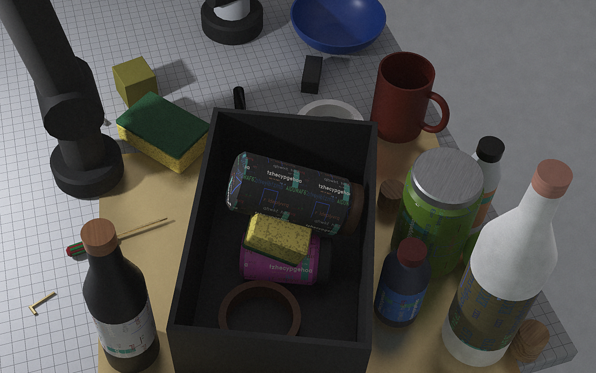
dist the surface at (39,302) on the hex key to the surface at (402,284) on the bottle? 42 centimeters
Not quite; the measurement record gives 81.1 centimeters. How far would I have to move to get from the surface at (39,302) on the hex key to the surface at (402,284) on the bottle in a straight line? 81.1 centimeters
